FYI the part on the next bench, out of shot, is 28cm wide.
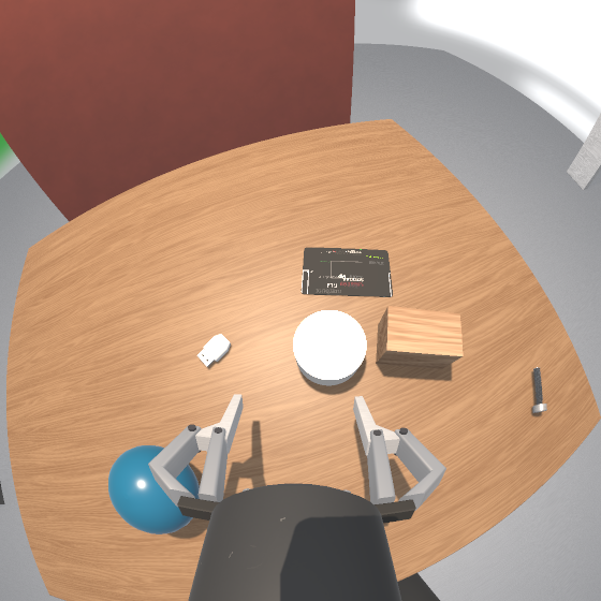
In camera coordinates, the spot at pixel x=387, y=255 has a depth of 27.1cm.
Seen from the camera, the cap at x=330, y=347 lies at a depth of 20.6cm.
